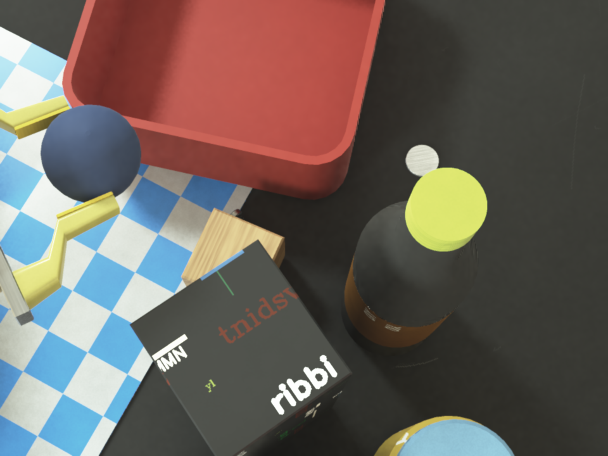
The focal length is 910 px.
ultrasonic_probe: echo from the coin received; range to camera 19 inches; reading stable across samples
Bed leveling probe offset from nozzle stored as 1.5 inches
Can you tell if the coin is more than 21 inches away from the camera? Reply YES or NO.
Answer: NO.
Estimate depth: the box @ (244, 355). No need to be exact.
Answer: 12 inches.
